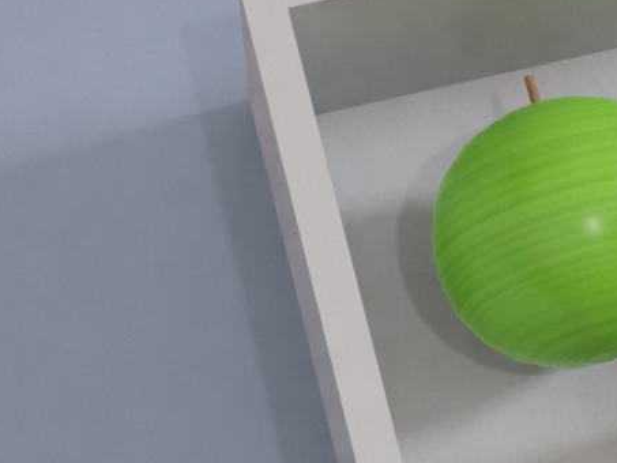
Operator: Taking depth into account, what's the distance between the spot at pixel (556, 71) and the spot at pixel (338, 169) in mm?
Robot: 64mm
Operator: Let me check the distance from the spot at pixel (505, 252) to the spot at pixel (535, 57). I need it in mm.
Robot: 90mm
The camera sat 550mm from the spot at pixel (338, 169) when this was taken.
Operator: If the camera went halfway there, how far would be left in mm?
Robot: 275mm
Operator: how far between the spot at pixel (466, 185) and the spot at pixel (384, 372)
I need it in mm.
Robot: 65mm
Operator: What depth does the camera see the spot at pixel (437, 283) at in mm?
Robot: 540mm
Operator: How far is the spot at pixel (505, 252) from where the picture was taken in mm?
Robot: 480mm
